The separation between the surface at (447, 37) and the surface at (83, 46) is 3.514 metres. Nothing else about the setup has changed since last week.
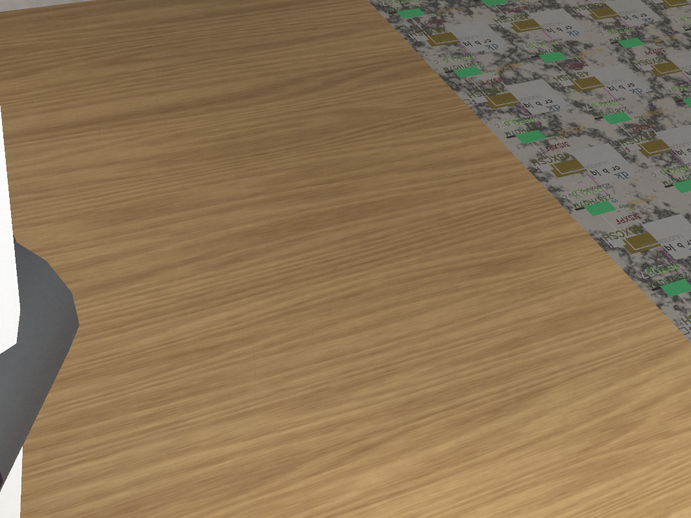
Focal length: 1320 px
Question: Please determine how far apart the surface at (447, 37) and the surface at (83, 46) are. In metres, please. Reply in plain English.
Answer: Between the surface at (447, 37) and the surface at (83, 46), the distance is 3.514 metres.

